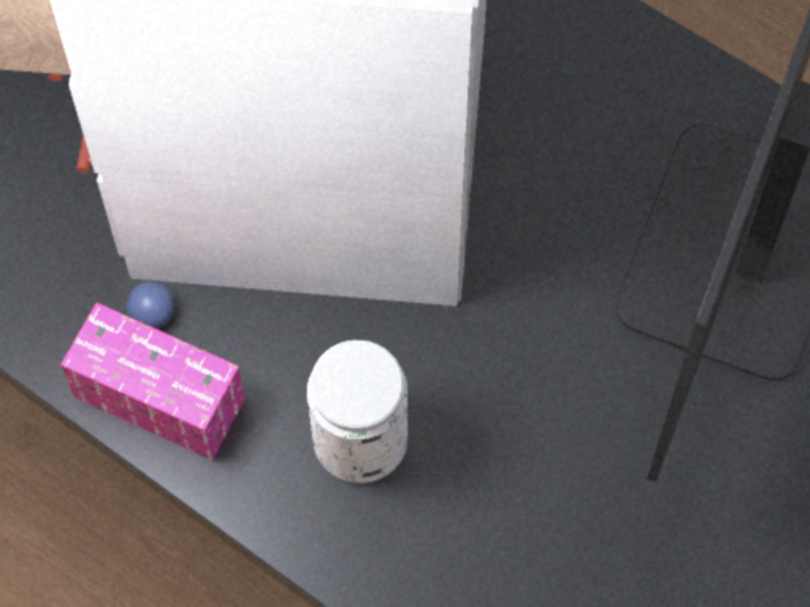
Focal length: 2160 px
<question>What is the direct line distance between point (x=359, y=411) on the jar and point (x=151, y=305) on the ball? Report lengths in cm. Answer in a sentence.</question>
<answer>They're about 25 centimetres apart.</answer>
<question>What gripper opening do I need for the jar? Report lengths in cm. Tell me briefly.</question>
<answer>Maybe 8 centimetres.</answer>
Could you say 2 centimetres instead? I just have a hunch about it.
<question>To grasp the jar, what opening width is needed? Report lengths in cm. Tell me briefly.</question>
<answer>8 centimetres wide.</answer>
